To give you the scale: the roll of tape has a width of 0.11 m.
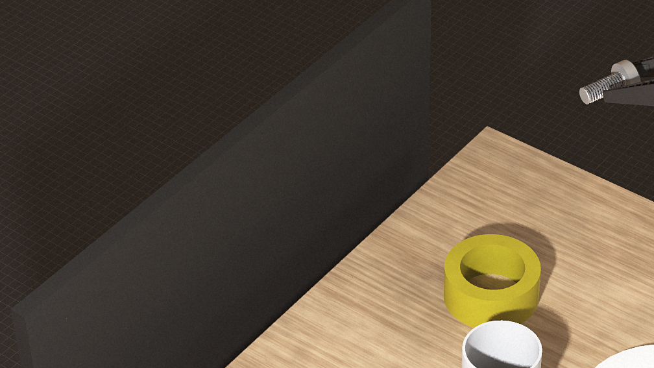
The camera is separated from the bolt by 2.14 m.
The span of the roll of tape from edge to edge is 0.11 m.
